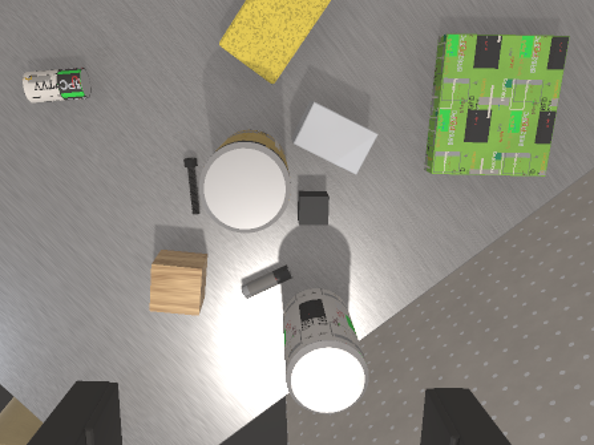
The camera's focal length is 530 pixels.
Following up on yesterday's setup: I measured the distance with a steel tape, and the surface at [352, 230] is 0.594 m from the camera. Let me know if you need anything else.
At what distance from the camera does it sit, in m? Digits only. 0.594
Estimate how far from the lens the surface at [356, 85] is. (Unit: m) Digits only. 0.557
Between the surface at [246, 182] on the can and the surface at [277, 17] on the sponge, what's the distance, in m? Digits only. 0.175
